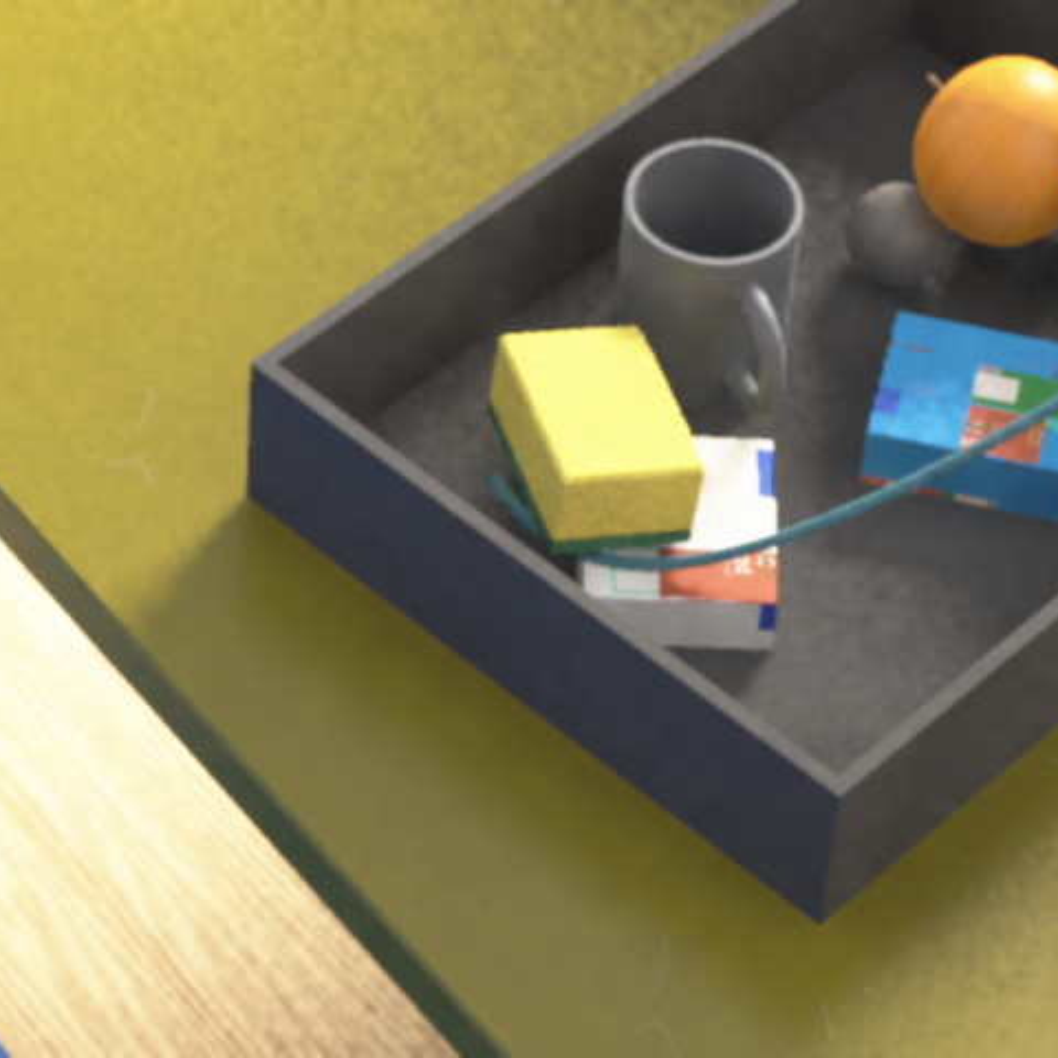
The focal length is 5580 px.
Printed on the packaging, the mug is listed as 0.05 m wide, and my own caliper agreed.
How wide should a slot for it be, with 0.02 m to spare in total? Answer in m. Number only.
0.07
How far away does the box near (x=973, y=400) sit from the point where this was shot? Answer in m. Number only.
1.61
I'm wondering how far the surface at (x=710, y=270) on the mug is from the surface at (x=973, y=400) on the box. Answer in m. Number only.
0.09
